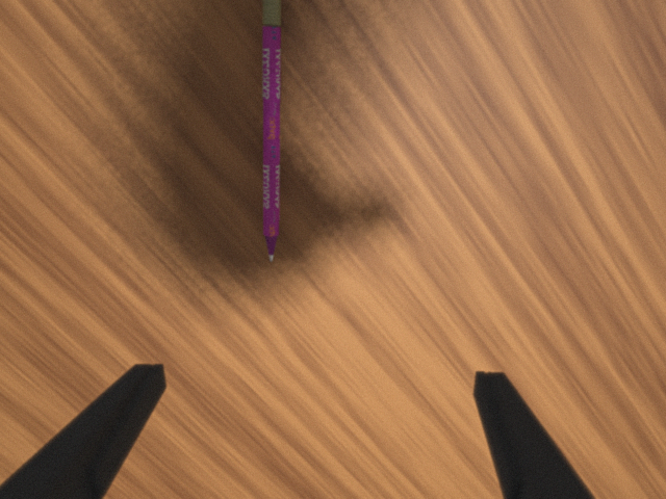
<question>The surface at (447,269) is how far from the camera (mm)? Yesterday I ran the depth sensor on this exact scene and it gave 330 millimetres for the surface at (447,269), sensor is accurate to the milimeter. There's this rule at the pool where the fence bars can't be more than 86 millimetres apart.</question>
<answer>330 millimetres.</answer>
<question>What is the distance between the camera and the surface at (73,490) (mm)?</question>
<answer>110 millimetres.</answer>
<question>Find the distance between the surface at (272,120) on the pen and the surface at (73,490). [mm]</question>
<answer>221 millimetres.</answer>
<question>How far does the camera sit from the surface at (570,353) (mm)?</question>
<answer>348 millimetres.</answer>
